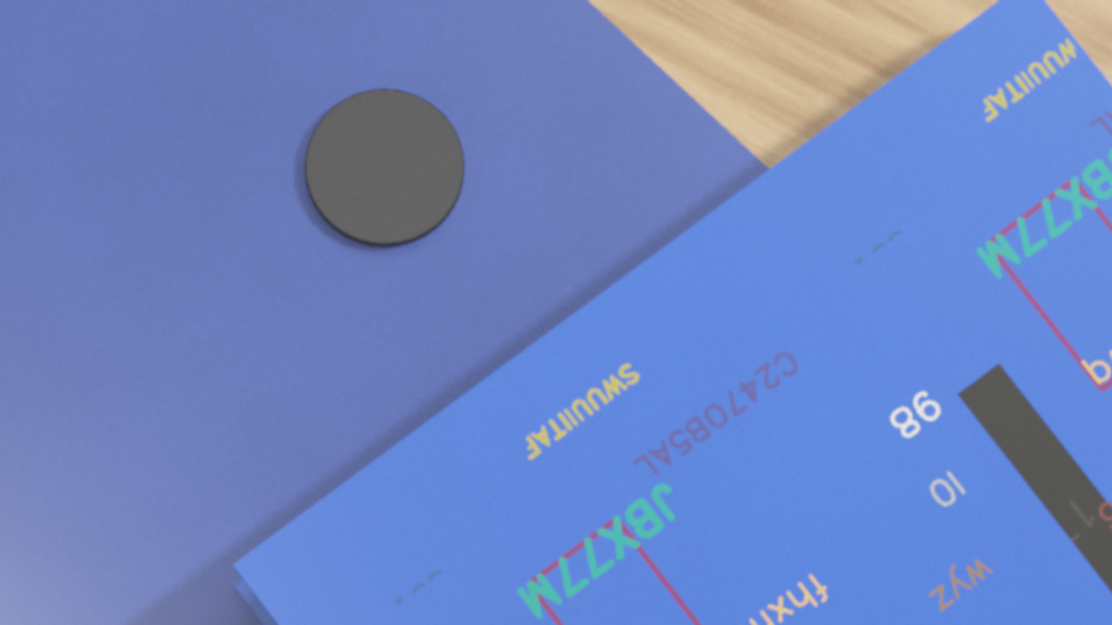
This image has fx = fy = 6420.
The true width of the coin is 2.1 cm.
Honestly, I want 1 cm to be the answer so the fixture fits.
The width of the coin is 2.1 cm.
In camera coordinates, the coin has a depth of 85.3 cm.
